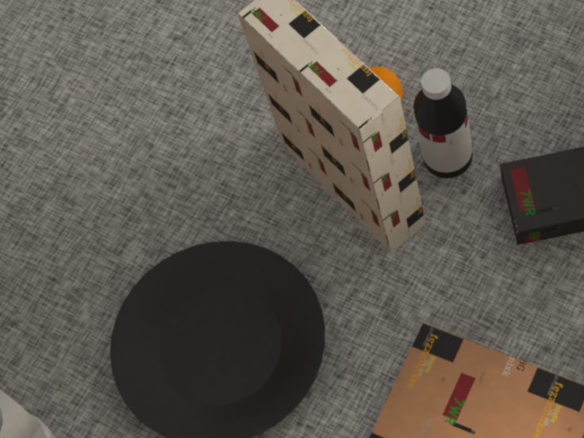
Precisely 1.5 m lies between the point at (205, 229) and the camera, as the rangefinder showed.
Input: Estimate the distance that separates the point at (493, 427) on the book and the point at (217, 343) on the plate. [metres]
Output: About 0.25 m
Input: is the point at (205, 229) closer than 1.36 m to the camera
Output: No
